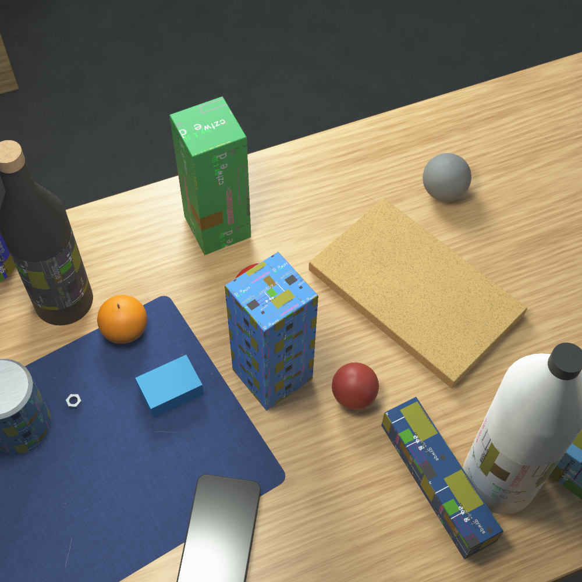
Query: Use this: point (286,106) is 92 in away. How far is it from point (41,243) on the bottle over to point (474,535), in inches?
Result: 21
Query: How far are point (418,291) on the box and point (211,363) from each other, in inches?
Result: 10
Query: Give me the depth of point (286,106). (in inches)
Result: 92
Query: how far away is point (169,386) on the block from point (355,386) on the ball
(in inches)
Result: 8
